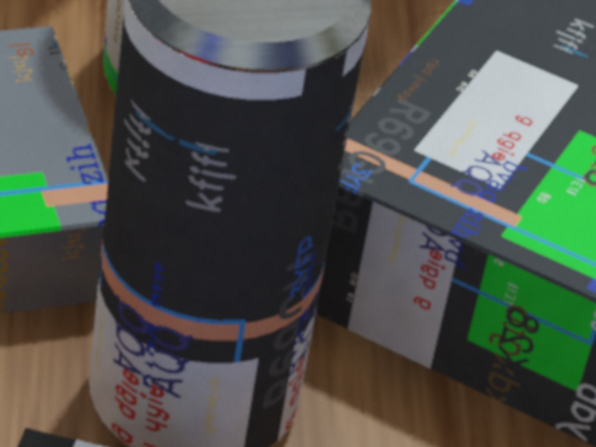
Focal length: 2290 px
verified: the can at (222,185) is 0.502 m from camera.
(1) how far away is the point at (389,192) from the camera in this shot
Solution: approximately 0.584 m
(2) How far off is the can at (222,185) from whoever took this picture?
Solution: 0.502 m
